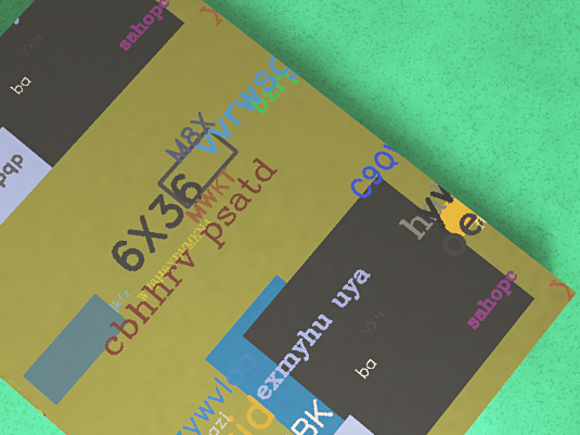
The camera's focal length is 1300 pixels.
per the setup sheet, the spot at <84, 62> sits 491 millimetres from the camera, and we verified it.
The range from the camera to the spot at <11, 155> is 482 millimetres.
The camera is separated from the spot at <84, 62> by 491 millimetres.
